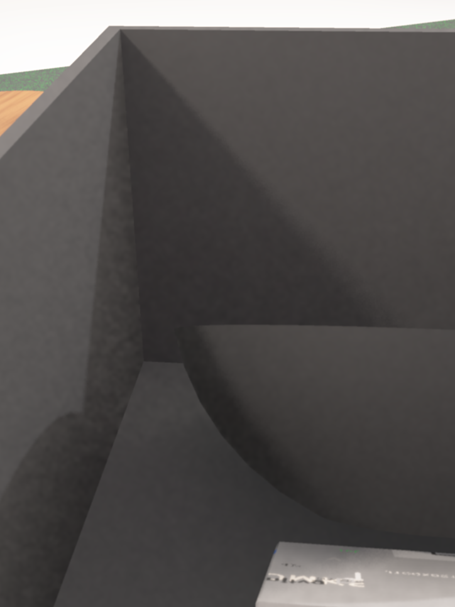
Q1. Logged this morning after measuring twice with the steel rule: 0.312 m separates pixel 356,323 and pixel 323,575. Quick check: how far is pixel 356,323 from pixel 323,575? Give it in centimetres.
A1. 31.2 cm

